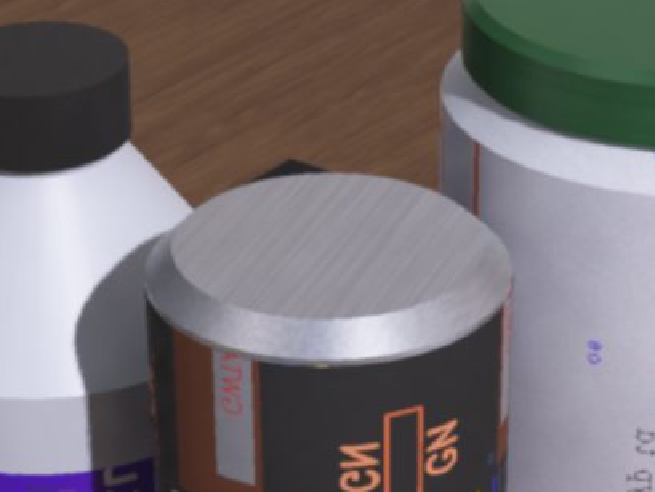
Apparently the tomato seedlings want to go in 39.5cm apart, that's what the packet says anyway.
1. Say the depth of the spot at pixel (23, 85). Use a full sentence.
The spot at pixel (23, 85) has a depth from the camera of 38.9cm.
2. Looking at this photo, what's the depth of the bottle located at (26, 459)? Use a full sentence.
The bottle located at (26, 459) has a depth from the camera of 39.5cm.
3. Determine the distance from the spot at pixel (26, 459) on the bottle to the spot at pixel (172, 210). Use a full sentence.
The spot at pixel (26, 459) on the bottle and the spot at pixel (172, 210) are 4.8cm apart.
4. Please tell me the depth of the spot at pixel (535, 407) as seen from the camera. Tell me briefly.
The camera depth at the spot at pixel (535, 407) is 45cm.
